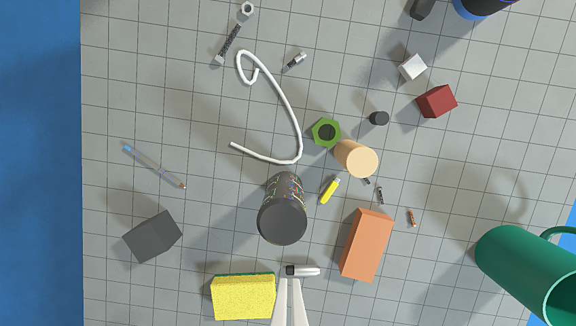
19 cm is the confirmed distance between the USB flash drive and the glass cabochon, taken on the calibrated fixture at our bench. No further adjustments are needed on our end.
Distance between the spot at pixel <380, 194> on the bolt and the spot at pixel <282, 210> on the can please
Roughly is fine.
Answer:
19 cm
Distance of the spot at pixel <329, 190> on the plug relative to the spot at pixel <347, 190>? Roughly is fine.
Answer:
3 cm
